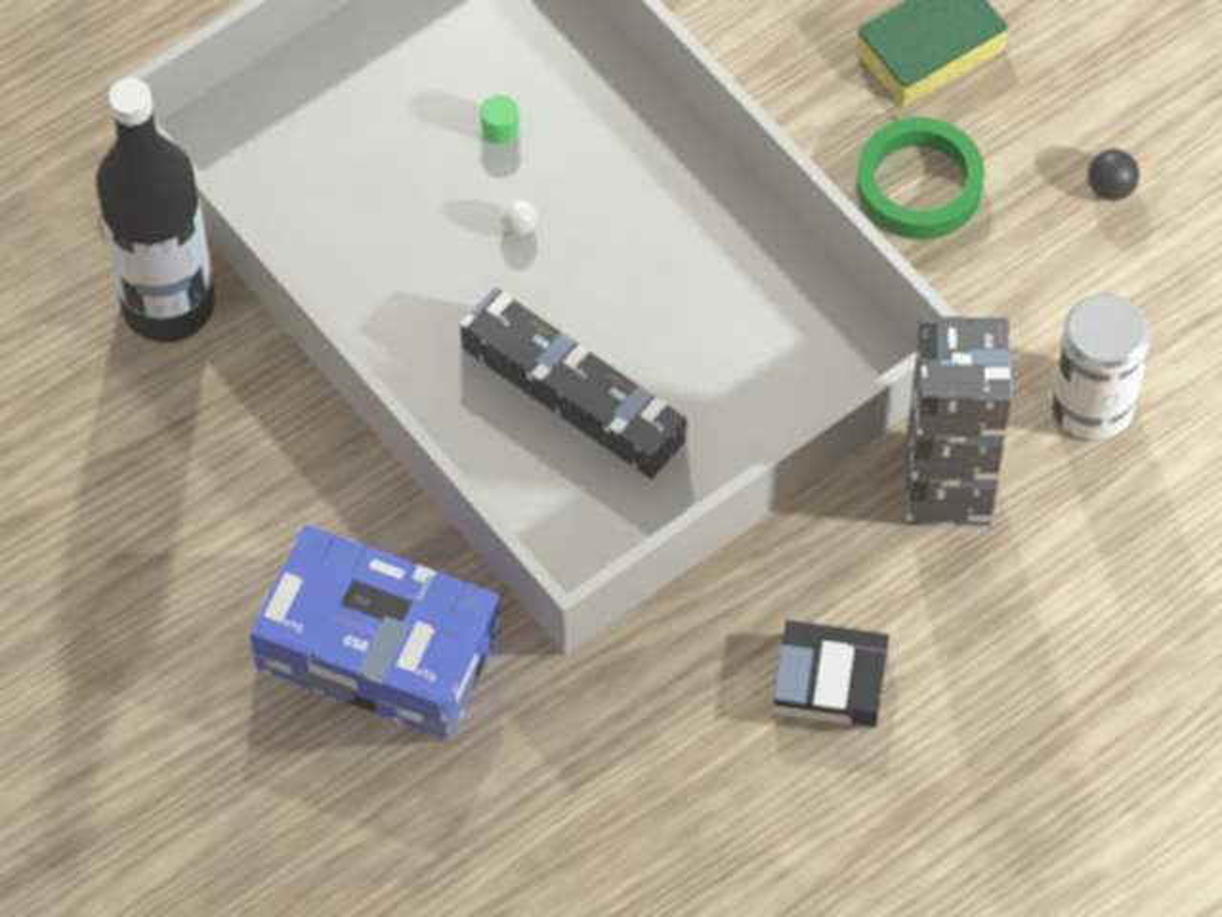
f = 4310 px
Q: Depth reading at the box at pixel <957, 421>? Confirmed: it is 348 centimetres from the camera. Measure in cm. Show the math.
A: Distance from the camera = 348.0 cm (as stated)
No estimate is needed, so the answer is 348.0 cm.
